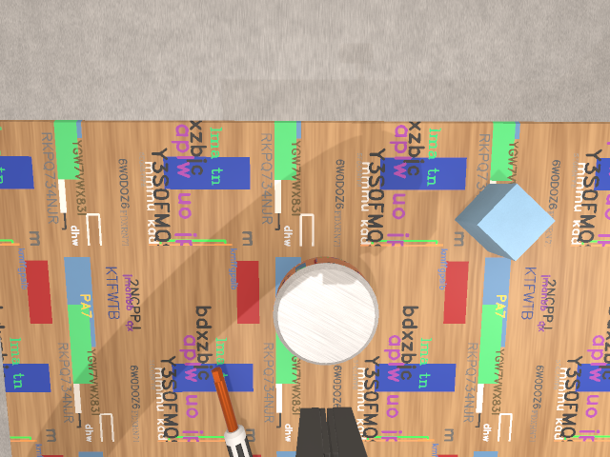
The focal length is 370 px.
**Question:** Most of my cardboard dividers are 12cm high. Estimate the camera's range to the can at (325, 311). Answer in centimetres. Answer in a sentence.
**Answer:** That's 28.9cm.

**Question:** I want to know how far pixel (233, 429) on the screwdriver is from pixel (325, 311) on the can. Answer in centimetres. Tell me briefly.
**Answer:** Estimated: 14.1cm.

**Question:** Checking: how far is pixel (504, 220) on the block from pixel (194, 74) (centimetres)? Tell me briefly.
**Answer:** About 116.2cm.

